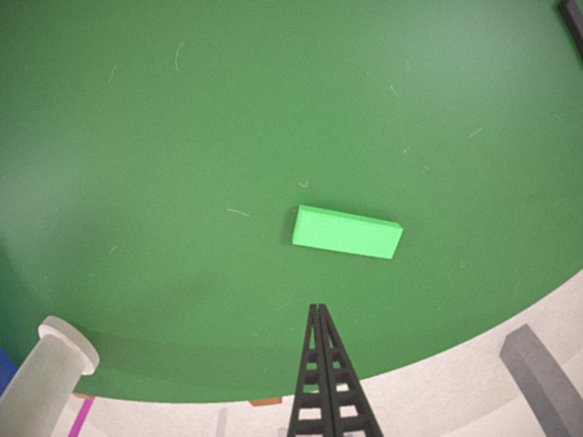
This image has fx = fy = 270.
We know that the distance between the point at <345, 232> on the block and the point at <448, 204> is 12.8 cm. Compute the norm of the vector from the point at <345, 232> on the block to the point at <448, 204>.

12.8 cm

